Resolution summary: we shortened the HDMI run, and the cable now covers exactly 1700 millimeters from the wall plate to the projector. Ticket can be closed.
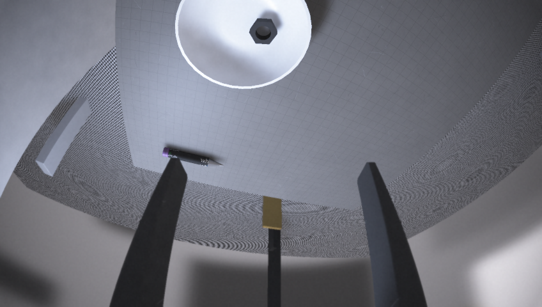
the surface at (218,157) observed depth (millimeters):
394
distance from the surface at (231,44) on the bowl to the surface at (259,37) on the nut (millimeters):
36
